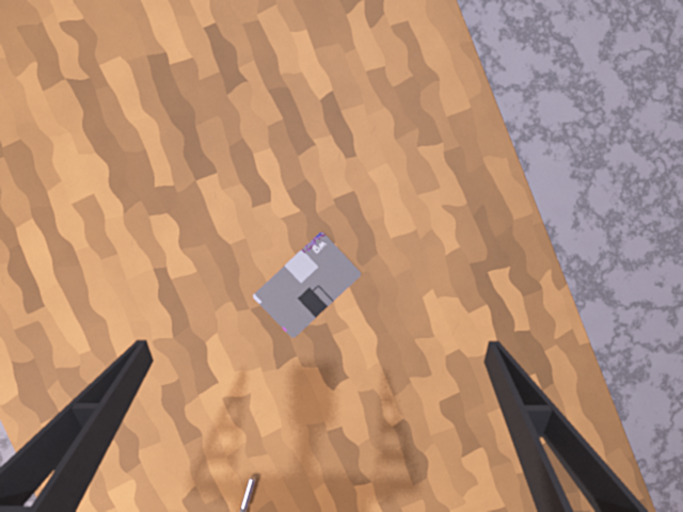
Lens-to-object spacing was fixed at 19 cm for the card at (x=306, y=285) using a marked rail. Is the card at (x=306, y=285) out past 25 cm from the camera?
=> No
